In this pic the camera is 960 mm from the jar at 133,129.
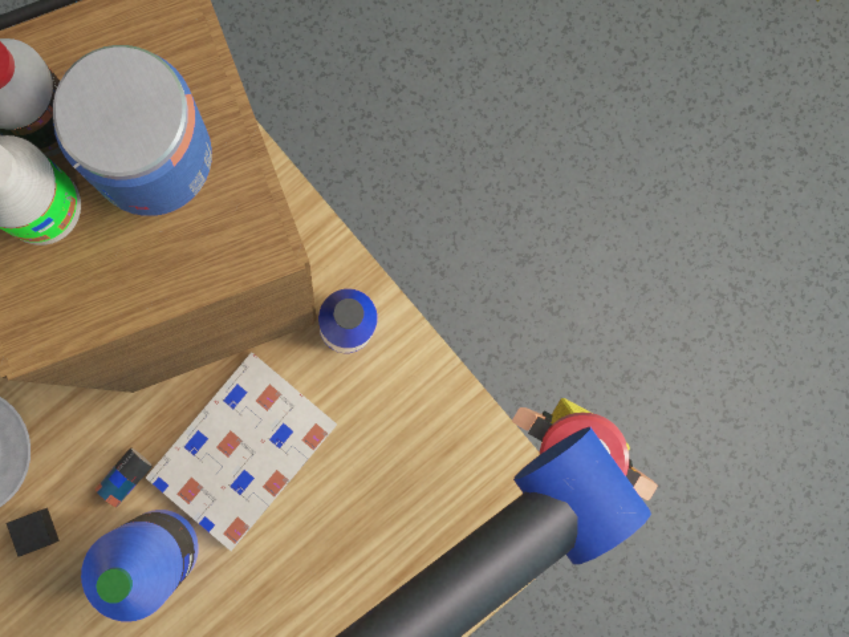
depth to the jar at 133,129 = 960 mm
